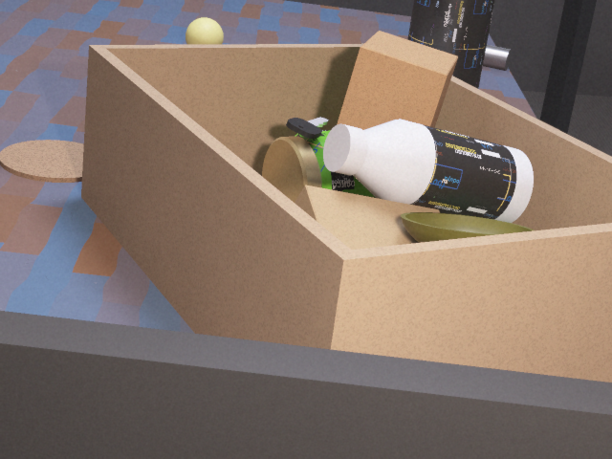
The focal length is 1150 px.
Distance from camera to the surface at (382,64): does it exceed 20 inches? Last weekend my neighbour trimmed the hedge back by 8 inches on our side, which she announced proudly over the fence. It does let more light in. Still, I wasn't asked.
yep
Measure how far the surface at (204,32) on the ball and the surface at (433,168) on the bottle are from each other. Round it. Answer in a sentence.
A string stretched from the surface at (204,32) on the ball to the surface at (433,168) on the bottle would measure 25 inches.
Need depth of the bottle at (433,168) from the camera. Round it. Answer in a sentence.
Seen from the camera, the bottle at (433,168) lies at a depth of 28 inches.
